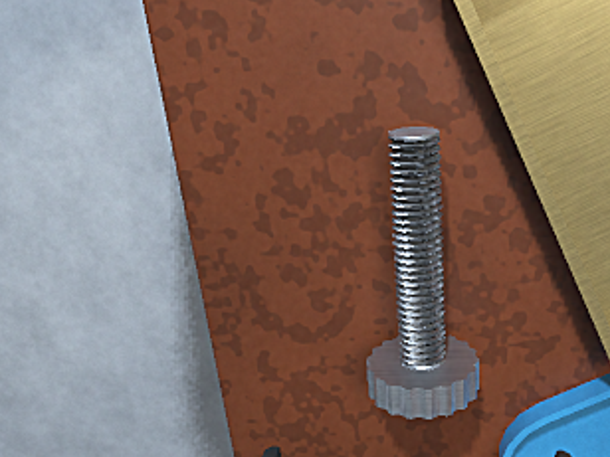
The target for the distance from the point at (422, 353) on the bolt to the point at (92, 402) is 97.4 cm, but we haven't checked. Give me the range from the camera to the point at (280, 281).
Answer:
roughly 31.1 cm
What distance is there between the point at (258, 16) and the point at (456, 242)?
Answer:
roughly 12 cm
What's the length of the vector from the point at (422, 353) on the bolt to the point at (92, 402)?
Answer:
roughly 105.1 cm
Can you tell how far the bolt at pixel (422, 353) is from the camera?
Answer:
roughly 27.4 cm
